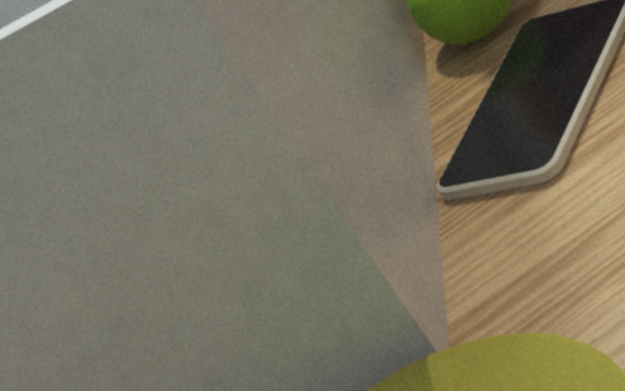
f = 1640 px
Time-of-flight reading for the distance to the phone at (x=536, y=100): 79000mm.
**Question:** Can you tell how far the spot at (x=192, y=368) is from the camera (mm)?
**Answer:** About 689mm.

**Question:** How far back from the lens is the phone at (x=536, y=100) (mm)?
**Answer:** That 79000mm doesn't fit this picture. I'd estimate 811mm.

